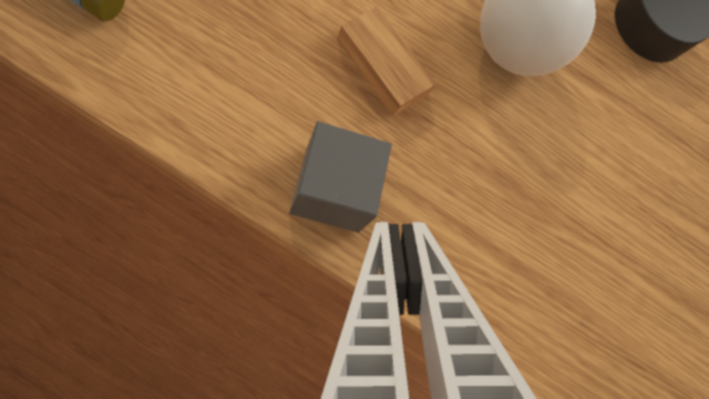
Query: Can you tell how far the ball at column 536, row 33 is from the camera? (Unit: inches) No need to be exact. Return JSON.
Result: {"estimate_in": 10}
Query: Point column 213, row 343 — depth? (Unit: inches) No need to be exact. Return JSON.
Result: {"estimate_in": 40}
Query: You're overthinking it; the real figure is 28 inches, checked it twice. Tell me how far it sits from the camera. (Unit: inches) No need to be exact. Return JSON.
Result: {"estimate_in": 28}
